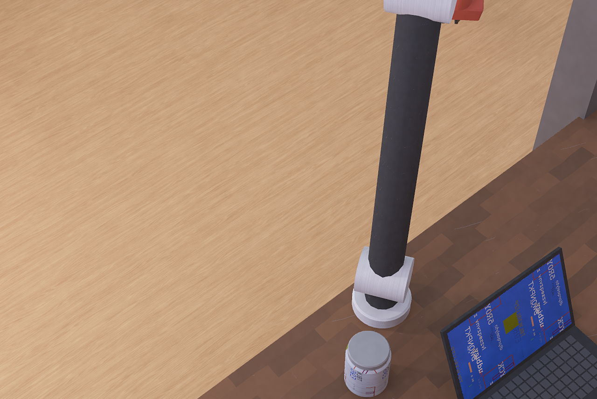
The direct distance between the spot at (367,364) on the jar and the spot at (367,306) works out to 0.2 metres.
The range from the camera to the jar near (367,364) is 1.72 metres.
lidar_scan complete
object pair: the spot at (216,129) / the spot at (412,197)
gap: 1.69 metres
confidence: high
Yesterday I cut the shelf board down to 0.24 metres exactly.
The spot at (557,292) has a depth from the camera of 1.83 metres.
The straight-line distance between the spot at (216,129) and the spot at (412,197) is 1.69 metres.
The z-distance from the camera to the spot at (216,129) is 3.28 metres.
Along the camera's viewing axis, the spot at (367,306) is 1.9 metres out.
